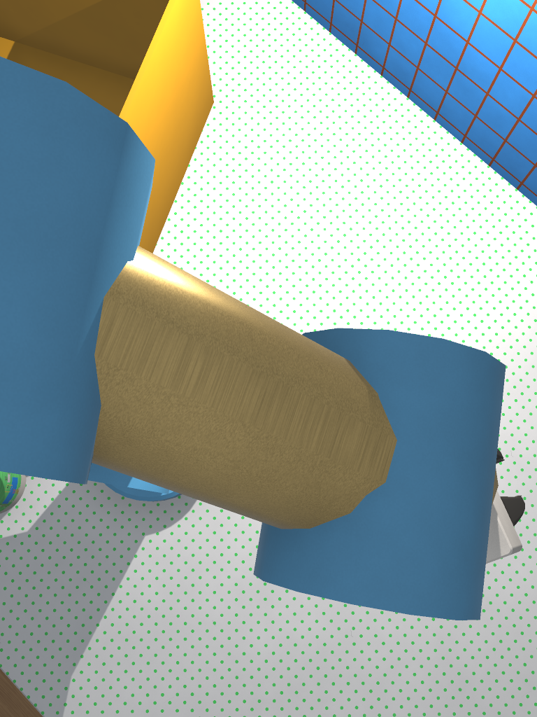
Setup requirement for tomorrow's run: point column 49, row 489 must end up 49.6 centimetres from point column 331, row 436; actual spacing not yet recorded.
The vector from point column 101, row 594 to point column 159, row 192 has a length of 41.2 centimetres.
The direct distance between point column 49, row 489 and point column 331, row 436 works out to 53.5 centimetres.
